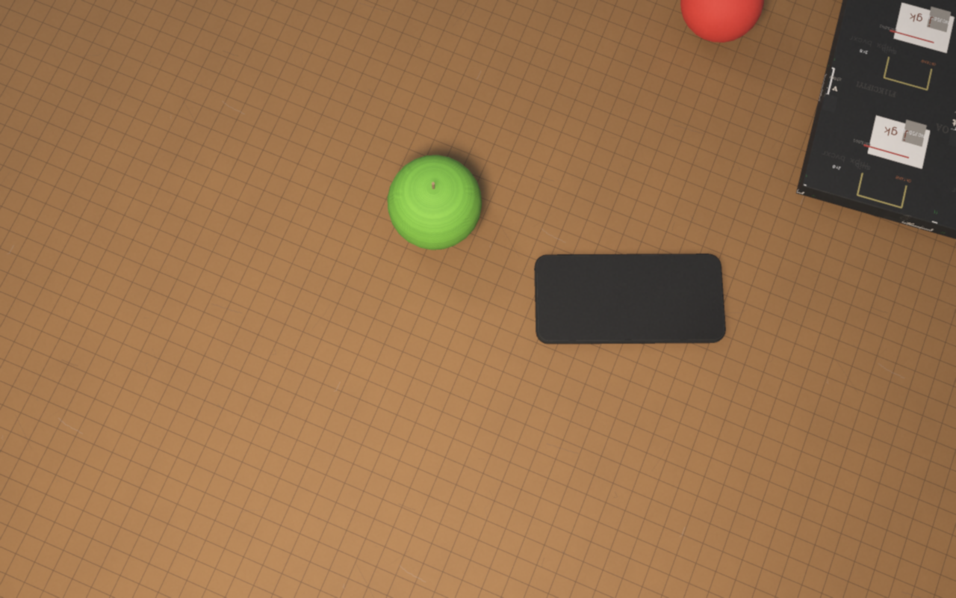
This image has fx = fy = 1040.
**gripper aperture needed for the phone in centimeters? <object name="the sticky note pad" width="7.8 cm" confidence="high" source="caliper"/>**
7.6

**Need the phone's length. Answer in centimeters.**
15.8

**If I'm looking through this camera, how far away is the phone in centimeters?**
87.7

